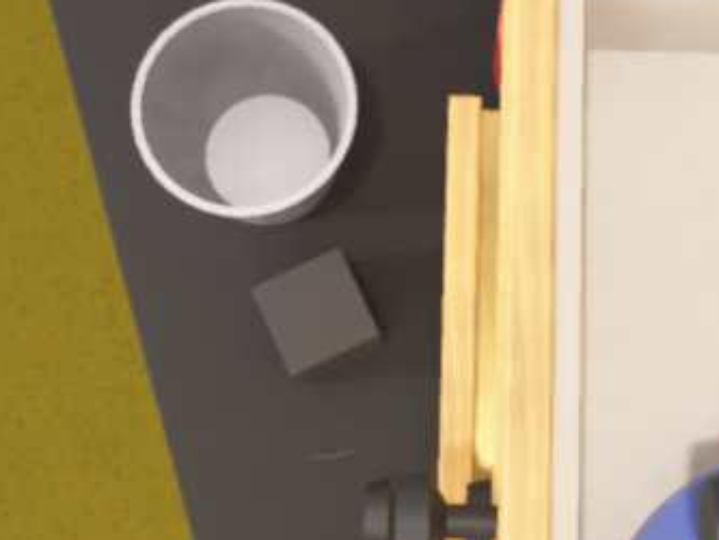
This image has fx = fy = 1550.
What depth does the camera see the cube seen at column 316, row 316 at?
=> 616 millimetres
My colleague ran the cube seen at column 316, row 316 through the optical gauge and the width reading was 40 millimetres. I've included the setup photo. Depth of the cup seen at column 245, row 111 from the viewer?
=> 710 millimetres
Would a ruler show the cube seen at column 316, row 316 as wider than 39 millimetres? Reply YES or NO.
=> YES
